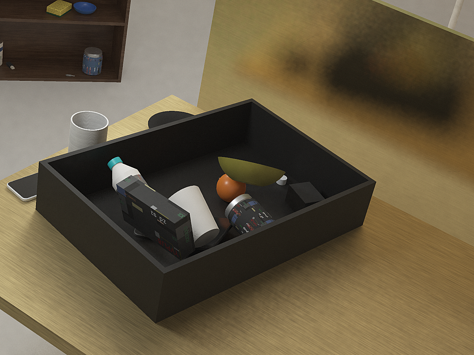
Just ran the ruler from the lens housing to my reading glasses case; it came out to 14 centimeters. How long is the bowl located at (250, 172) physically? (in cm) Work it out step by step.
Distance ≈ 192.0 cm
Opposite edges: (220, 166), (279, 179)
Apparent size = √((279 - 220)² + (179 - 166)²) = 60 px
Focal length ≈ 910 px
True size = distance × apparent size / focal length = 192.0 × 60 / 910 = 12.7 cm
